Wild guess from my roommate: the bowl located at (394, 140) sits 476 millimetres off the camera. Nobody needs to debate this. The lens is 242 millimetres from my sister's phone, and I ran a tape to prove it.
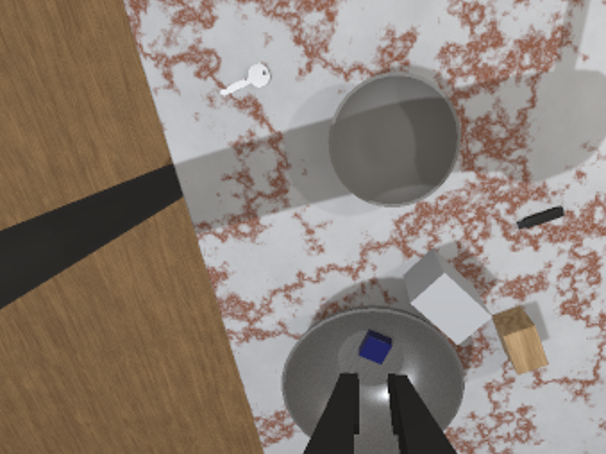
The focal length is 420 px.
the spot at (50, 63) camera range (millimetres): 1114
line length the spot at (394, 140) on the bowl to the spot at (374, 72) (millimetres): 61
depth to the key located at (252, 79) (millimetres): 389
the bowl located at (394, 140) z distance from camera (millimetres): 388
